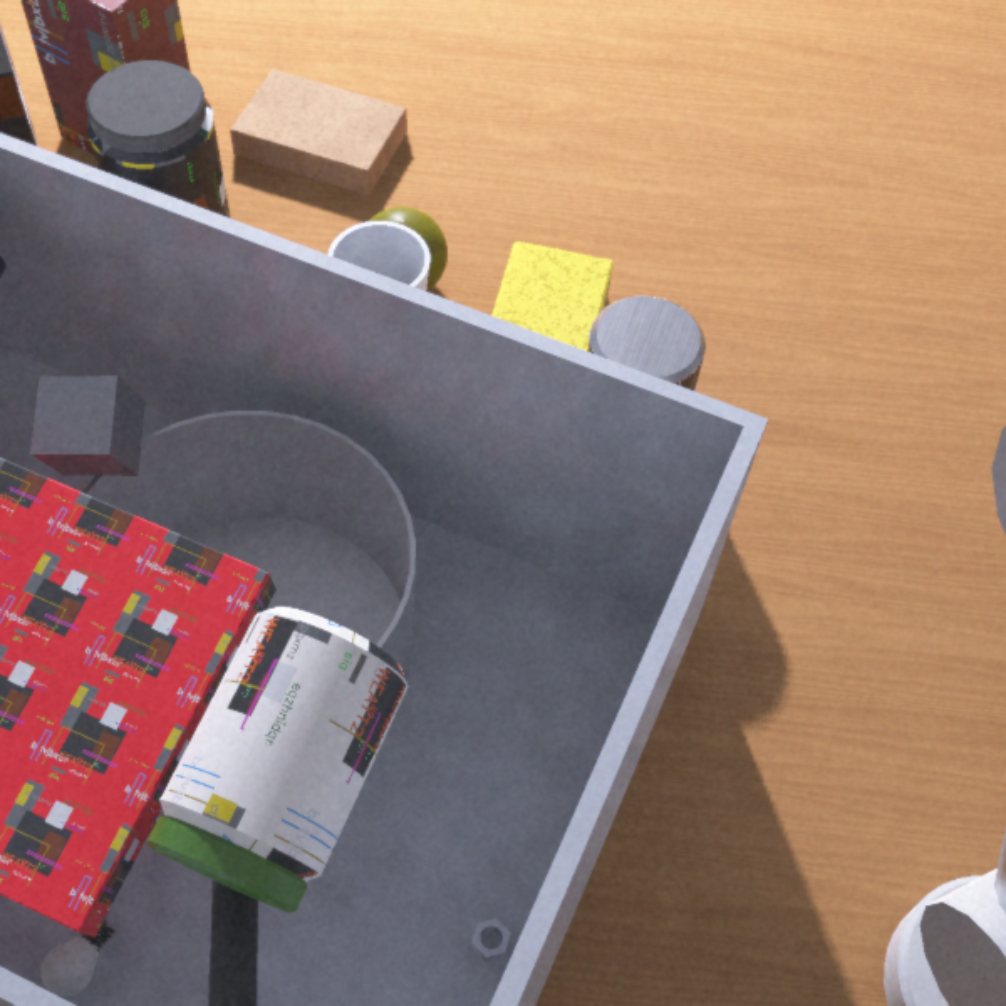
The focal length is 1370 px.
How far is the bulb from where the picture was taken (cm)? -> 72.7 centimetres.
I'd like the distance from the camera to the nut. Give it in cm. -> 76.2 centimetres.
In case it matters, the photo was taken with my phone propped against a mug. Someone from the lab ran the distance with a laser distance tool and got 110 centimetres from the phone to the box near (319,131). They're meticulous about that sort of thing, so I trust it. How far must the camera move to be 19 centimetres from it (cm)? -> 91 centimetres.
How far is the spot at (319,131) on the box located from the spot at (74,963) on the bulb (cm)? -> 66.1 centimetres.
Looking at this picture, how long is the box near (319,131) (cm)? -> 12.7 centimetres.
